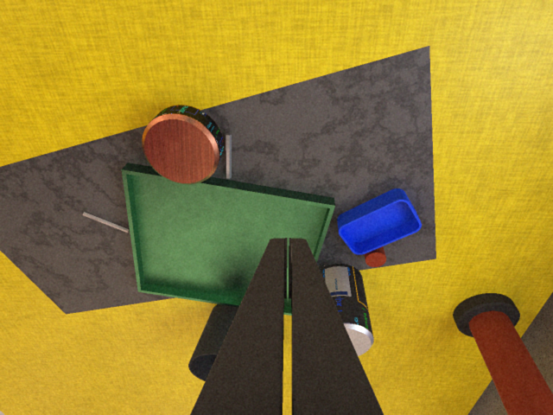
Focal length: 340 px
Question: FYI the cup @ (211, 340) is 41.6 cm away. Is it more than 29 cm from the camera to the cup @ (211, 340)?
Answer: yes

